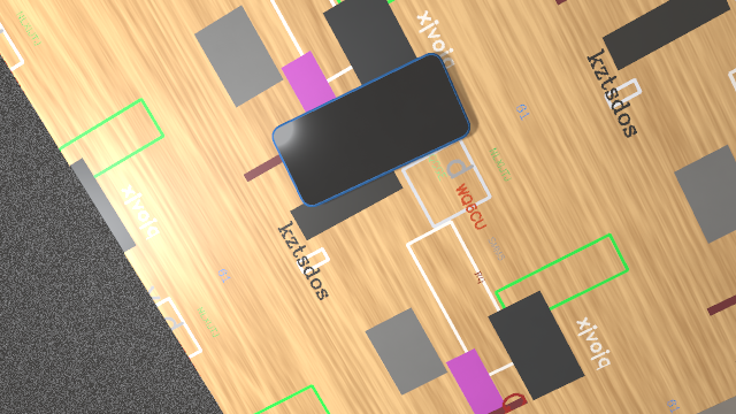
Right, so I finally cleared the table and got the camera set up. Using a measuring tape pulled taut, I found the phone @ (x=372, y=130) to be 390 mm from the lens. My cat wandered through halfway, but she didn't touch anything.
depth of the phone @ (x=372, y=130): 390 mm
